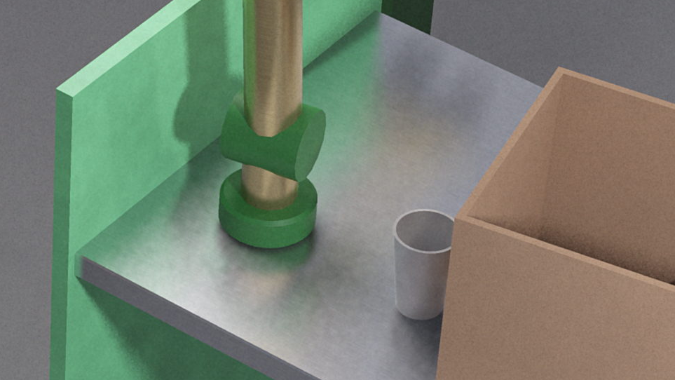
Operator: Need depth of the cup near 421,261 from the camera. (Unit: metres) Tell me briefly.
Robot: Roughly 3.34 meters.
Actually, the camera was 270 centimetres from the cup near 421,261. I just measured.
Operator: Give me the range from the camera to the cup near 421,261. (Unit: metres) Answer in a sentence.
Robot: It's 2.7 meters away.
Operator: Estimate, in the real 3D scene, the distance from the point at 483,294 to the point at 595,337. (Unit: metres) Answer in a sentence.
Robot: I get 0.09 meters.
